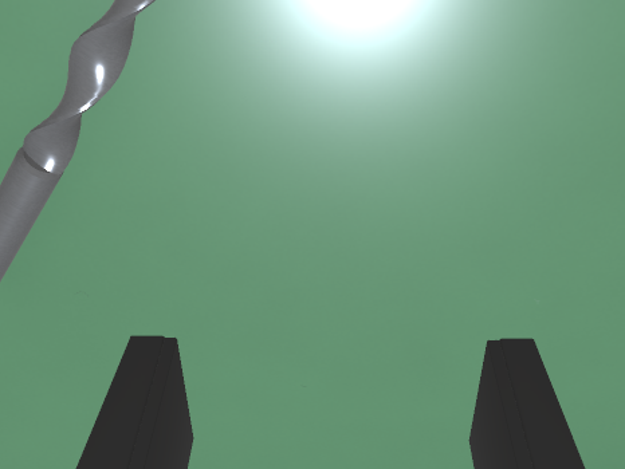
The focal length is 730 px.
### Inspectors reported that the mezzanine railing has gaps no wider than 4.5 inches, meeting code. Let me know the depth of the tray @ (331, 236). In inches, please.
5.5

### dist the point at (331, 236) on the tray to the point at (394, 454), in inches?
2.8

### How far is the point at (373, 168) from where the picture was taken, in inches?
5.2

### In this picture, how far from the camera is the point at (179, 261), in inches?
5.8

